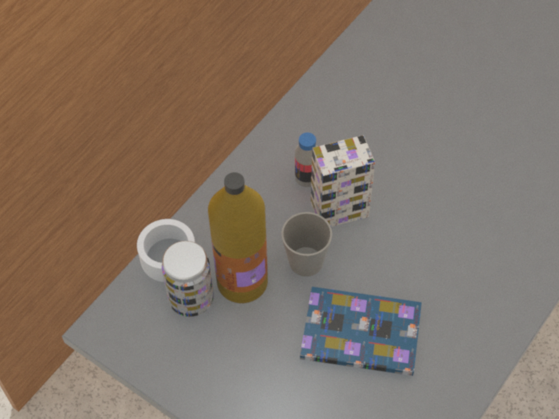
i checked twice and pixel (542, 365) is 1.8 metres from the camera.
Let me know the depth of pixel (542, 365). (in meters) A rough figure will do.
1.8
